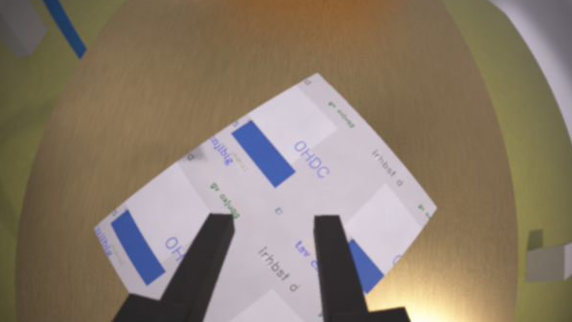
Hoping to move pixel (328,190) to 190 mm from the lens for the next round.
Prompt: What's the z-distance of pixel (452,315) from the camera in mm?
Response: 184 mm

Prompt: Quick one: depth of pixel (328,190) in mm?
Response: 218 mm

